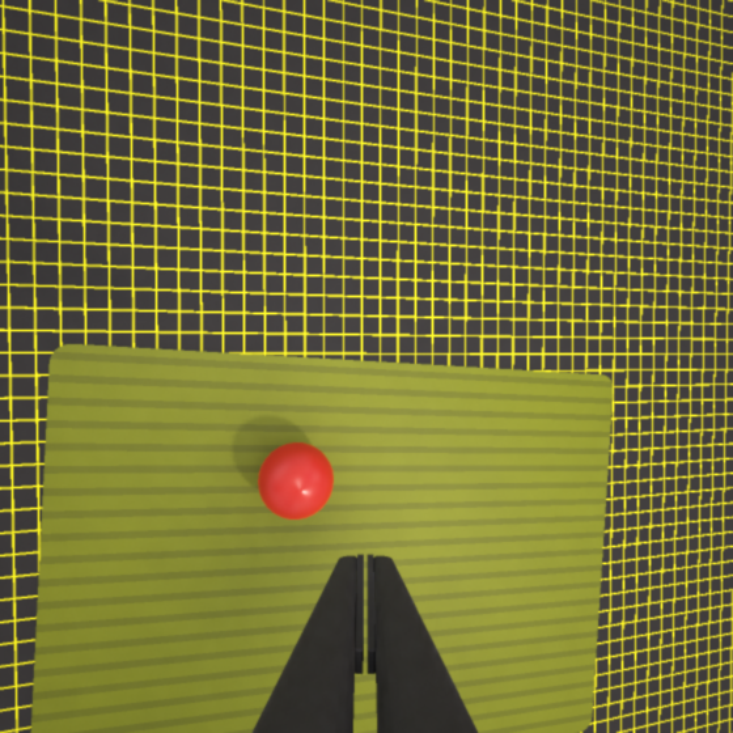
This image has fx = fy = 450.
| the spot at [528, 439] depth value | 0.32 m |
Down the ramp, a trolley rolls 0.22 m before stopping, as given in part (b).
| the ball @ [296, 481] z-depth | 0.24 m |
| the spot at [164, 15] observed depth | 0.26 m |
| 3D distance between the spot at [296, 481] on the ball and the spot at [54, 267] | 0.18 m |
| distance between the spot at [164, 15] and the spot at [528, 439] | 0.35 m |
